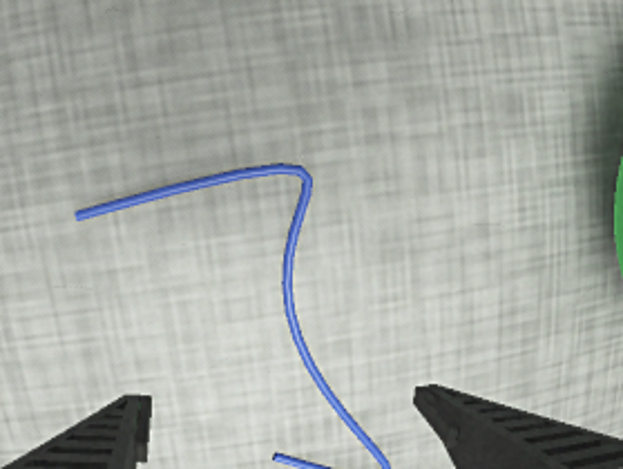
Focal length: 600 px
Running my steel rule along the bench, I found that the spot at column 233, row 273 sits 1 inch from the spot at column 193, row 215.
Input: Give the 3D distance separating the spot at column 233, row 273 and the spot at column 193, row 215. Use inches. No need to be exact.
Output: 1 inch.
